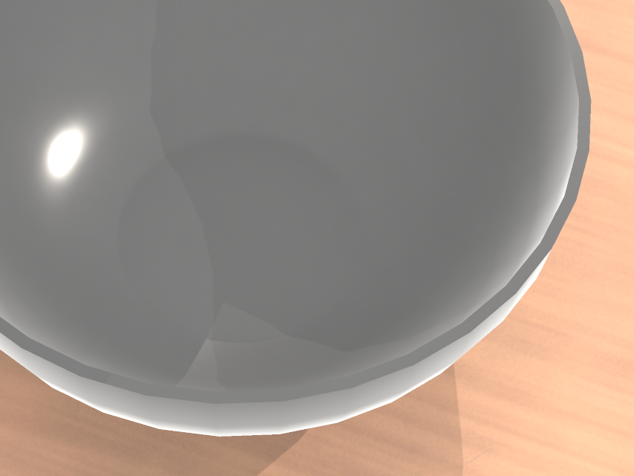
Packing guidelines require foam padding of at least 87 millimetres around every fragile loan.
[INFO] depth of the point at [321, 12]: 475 millimetres
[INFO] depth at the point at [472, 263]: 432 millimetres
